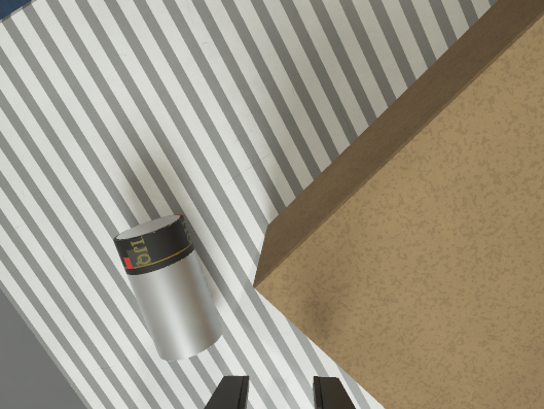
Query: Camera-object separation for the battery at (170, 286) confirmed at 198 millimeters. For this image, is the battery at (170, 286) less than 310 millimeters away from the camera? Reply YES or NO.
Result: YES
